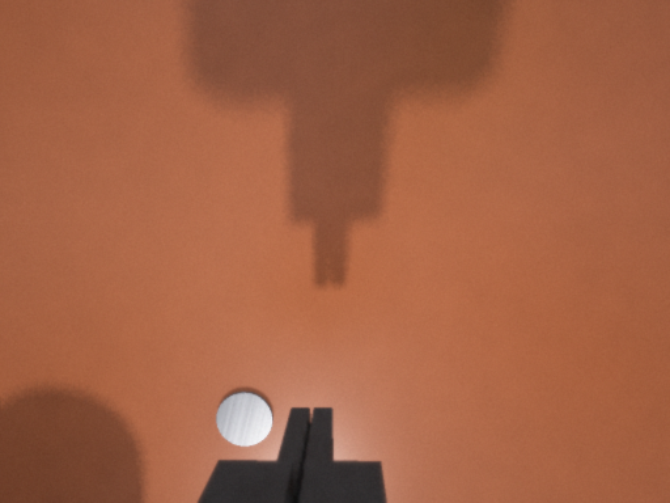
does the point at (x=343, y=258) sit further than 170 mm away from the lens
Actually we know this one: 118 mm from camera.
no

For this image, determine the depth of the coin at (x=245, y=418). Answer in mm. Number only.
122

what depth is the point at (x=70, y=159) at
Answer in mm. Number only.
114

